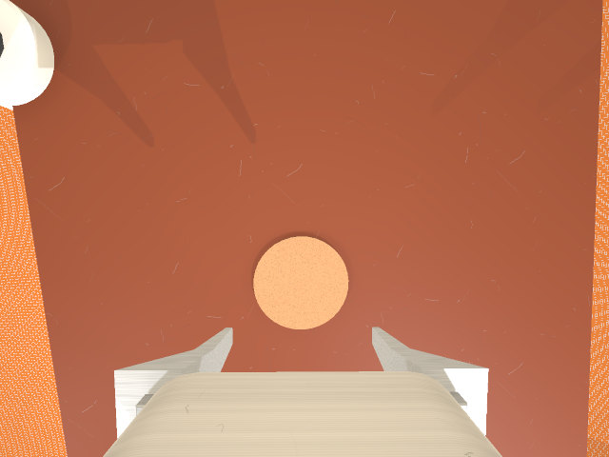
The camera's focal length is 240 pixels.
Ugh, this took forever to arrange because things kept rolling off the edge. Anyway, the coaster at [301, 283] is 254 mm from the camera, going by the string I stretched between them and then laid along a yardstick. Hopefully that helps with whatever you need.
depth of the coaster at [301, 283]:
254 mm.
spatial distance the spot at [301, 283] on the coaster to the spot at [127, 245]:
182 mm.
